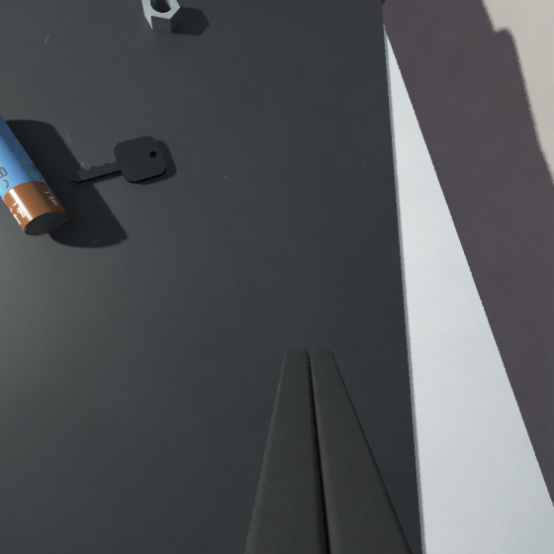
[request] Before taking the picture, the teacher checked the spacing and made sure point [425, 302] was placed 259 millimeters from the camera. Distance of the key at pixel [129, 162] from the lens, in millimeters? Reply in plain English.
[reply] The depth is 227 millimeters.
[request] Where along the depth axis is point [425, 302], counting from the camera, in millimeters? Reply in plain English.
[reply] The camera is 259 millimeters from point [425, 302].
